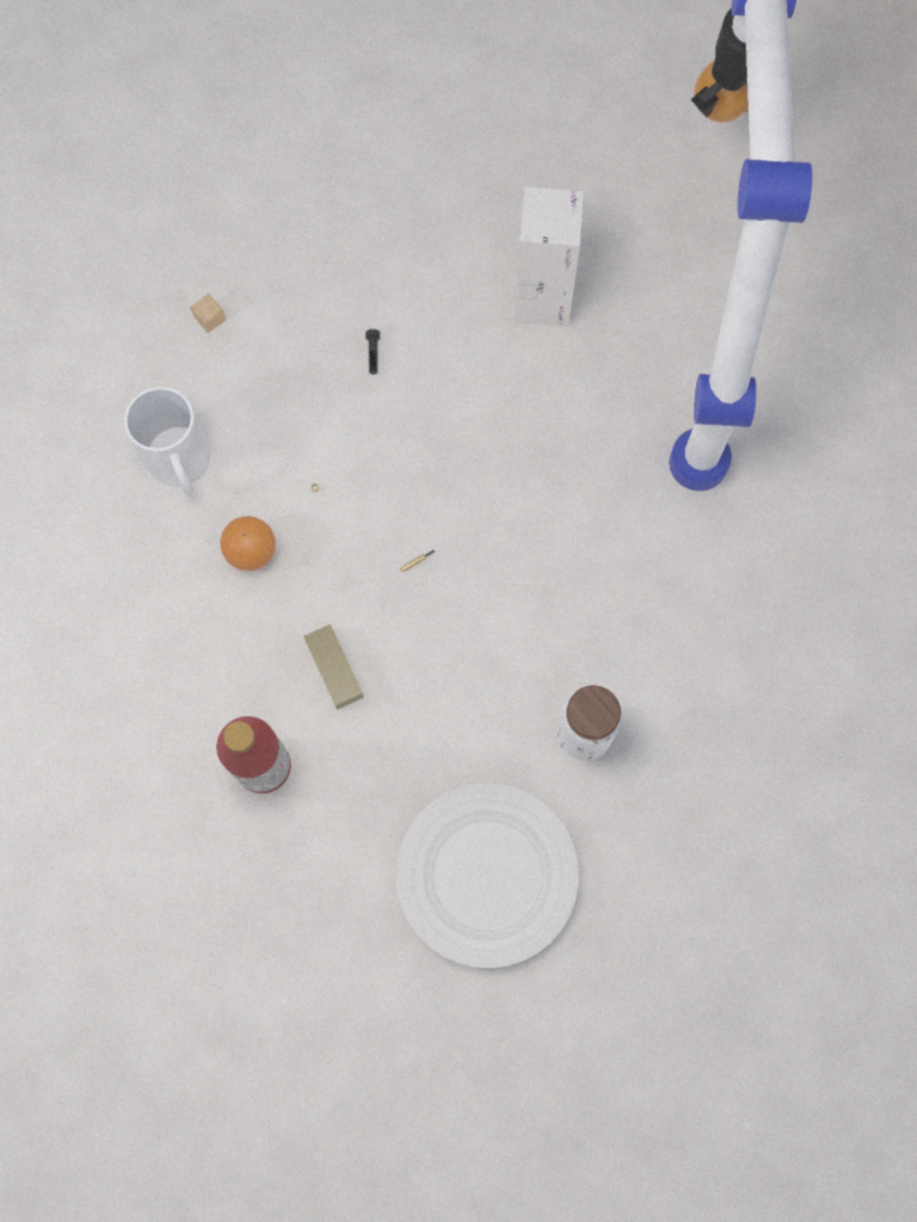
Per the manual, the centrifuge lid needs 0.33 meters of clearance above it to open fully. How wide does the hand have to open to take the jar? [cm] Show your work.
Depth ≈ 150.9 cm
Endpoints: (563, 710), (614, 735)
Size in pixels = √((614 − 563)² + (735 − 710)²) = 57 px
Focal length ≈ 1420 px
Actual size = depth × size in pixels ÷ focal length = 150.9 × 57 ÷ 1420 = 6.1 cm
